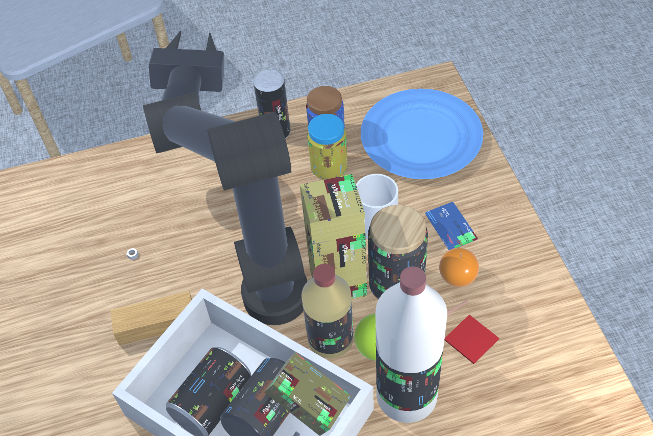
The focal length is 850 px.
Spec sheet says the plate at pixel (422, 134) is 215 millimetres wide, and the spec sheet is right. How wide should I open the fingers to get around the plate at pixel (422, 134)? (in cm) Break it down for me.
Real size = 21.5 cm (from the question)
There's nothing to calculate: the width is 21.5 cm.
